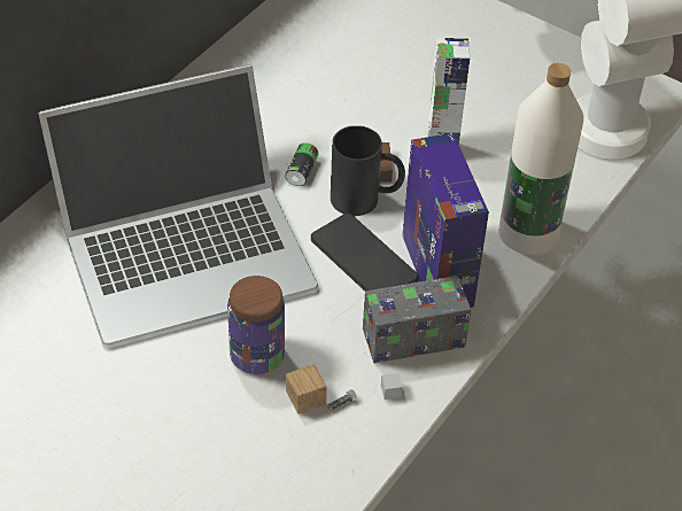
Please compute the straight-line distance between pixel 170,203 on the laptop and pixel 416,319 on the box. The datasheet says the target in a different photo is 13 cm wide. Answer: 43 cm
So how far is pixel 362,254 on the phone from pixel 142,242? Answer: 31 cm
